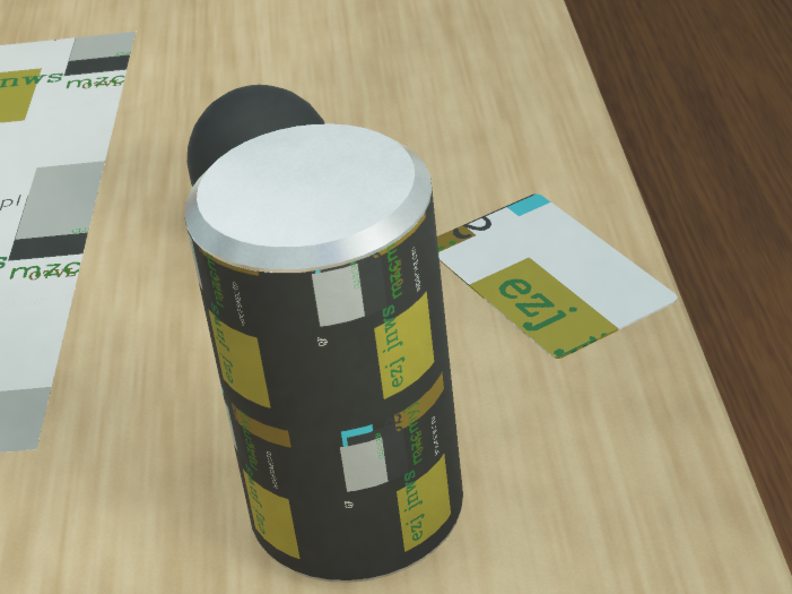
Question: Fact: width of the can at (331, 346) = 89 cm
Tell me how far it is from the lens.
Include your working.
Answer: 89 cm can't be right, so I'll go by the picture.
Physical size ≈ 6.3 cm
Opposite edges: (219, 377), (445, 329)
Size in the image = sqrt((445 - 219)^2 + (377 - 329)^2) = 231 px
Focal length ≈ 1550 px
Distance = focal length * physical size / size in the image = 1550 * 6.3 / 231 = 42.3 cm
